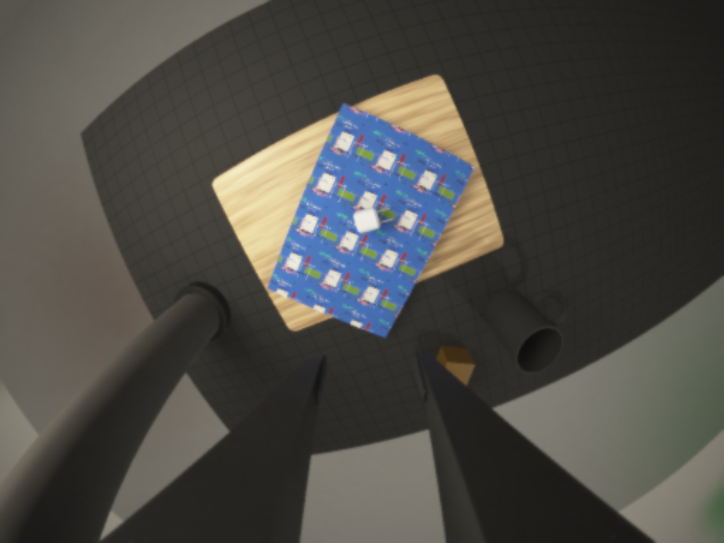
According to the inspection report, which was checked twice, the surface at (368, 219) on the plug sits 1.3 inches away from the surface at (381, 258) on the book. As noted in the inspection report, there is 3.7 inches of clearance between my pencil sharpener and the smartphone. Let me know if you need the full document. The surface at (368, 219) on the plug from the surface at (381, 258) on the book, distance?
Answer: 1.3 inches
